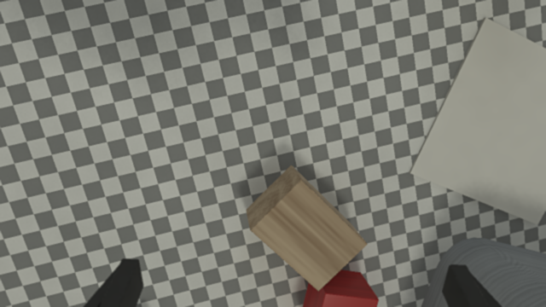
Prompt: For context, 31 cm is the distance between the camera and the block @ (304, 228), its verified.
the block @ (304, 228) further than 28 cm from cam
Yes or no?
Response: yes

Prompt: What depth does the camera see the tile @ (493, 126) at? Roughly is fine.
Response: roughly 36 cm

